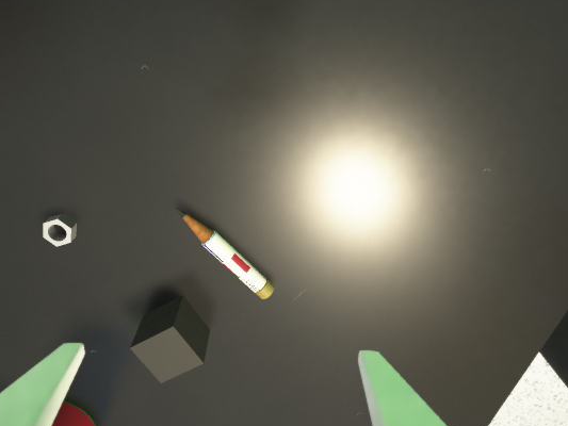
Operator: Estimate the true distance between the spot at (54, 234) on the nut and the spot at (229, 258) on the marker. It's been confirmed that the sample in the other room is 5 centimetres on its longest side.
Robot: approximately 12.6 centimetres
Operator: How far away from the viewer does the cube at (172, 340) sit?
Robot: approximately 31.5 centimetres
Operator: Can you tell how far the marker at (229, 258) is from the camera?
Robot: approximately 31.8 centimetres
